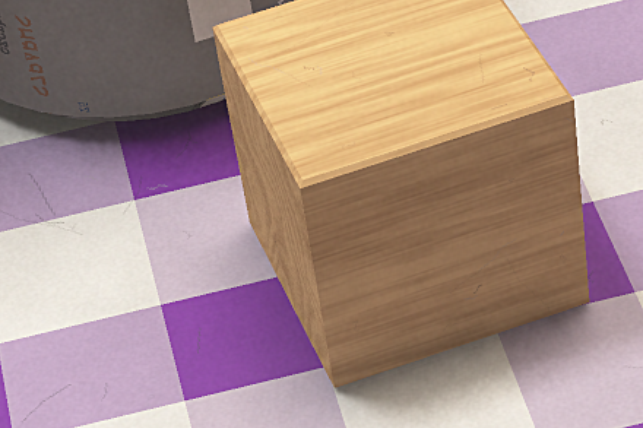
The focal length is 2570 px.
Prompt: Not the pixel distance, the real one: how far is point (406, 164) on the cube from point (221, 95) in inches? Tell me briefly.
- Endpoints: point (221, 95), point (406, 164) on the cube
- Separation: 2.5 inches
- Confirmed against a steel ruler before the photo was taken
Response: Straight line: 2.5 inches.

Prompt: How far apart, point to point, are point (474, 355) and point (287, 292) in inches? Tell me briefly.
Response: Straight line: 1 inch.

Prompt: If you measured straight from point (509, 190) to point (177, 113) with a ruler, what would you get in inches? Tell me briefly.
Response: 2.8 inches

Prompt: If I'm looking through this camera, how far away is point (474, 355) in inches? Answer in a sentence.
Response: The camera is 12.5 inches from point (474, 355).

